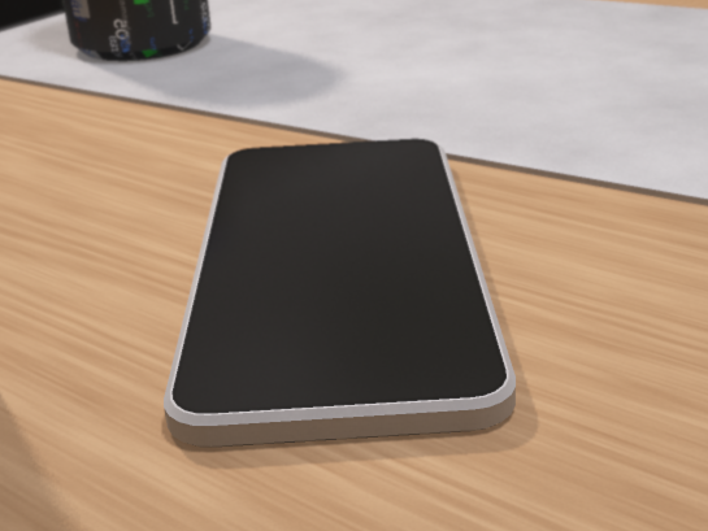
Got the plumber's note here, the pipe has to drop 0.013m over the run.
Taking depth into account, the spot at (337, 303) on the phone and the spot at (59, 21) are 0.362m apart.
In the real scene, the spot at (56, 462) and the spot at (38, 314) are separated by 0.063m, point to point.
